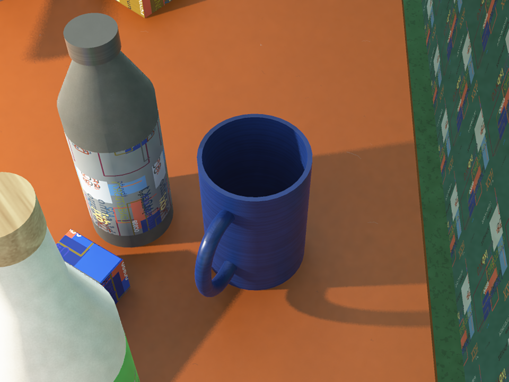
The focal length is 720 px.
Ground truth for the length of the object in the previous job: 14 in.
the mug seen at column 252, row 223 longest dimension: 4.8 in
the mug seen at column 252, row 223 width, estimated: 2.6 in
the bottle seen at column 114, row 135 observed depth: 16.8 in
